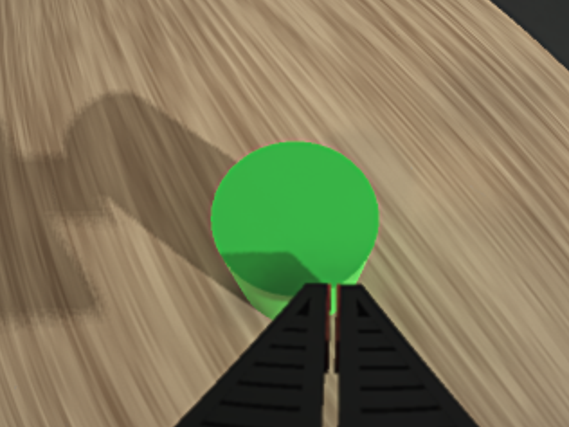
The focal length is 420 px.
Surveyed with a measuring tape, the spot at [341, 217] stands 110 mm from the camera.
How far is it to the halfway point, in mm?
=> 55 mm
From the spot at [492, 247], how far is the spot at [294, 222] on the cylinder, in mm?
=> Around 93 mm
